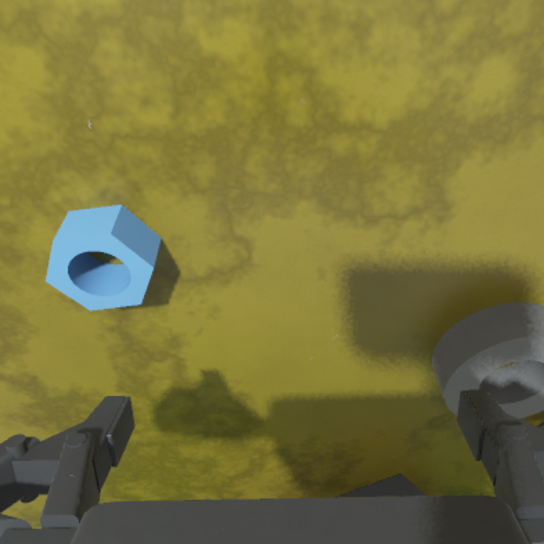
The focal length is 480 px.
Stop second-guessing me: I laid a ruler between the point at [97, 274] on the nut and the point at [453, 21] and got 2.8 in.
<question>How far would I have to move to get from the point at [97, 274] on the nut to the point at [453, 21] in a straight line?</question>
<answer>2.8 in</answer>
